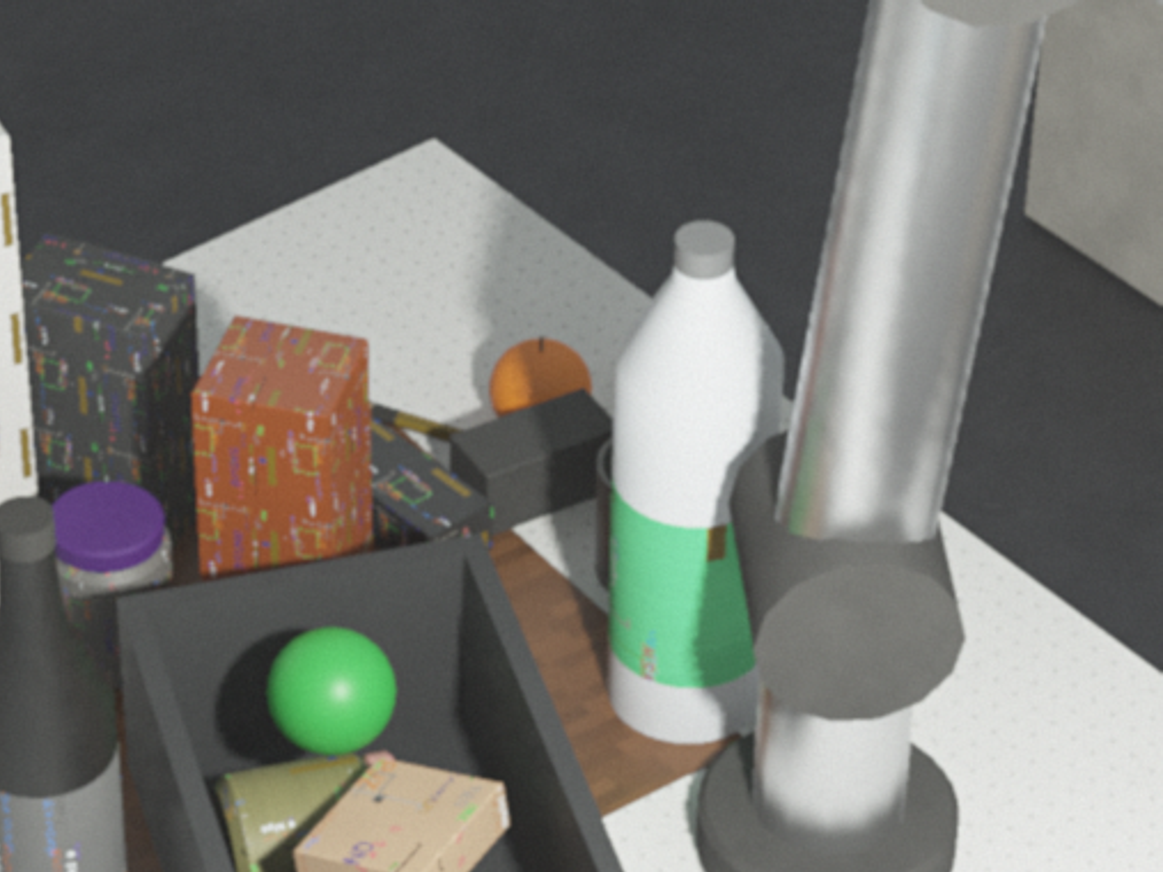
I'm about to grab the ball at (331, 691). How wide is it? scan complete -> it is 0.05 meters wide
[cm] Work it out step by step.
True span = 5.0 cm, as given
So the width is 5.0 cm.
